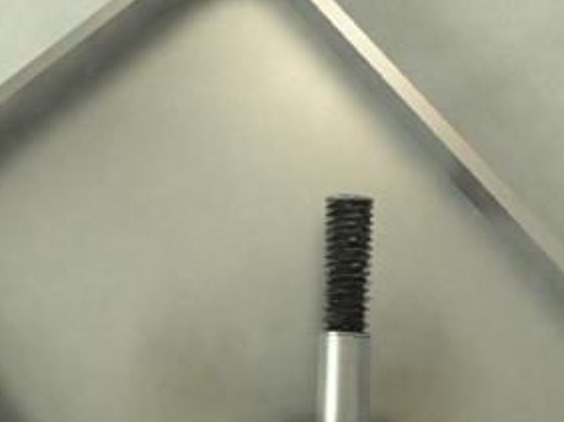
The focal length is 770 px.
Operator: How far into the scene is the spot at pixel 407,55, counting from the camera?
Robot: 274 millimetres
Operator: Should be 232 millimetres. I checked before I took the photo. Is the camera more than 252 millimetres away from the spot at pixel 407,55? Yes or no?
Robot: No
